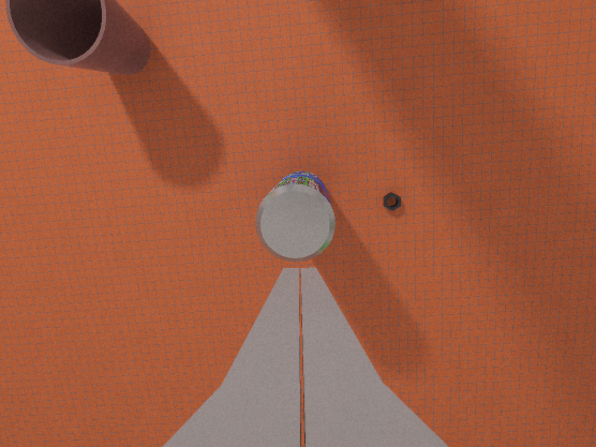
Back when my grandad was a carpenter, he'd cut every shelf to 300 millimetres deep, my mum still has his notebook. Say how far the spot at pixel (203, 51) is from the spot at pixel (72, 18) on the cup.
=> The 3D distance between the spot at pixel (72, 18) on the cup and the spot at pixel (203, 51) comes to 109 millimetres.
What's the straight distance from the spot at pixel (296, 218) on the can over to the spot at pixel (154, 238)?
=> Measured in 3D, the distance from the spot at pixel (296, 218) on the can to the spot at pixel (154, 238) is 215 millimetres.
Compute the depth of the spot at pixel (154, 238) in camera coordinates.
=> The distance between the lens and the spot at pixel (154, 238) is 367 millimetres.
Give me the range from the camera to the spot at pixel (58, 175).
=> The depth of the spot at pixel (58, 175) is 356 millimetres.
